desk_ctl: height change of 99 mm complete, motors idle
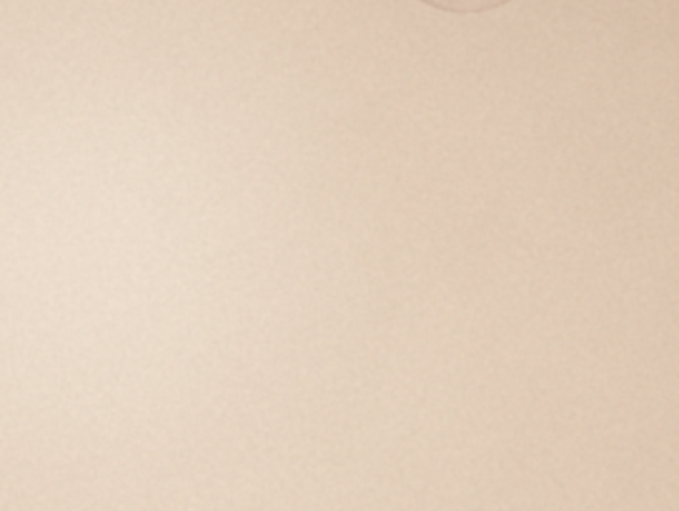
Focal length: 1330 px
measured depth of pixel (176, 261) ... 453 mm
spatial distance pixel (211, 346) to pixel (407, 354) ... 70 mm
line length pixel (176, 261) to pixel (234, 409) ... 58 mm
